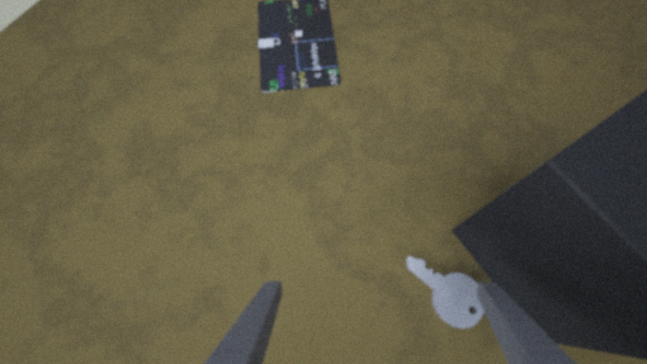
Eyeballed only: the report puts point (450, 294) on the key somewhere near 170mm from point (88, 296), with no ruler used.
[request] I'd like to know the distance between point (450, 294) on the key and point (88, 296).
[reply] Around 183mm.
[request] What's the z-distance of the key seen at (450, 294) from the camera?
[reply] Around 142mm.
